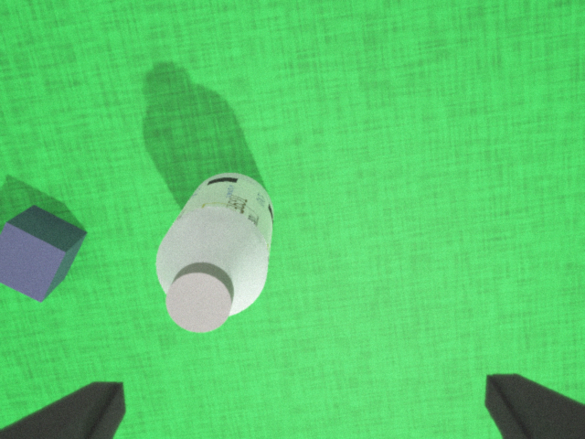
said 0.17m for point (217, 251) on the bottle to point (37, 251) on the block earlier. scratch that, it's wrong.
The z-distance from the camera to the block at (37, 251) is 0.365m.
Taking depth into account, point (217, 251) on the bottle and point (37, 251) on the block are 0.151m apart.
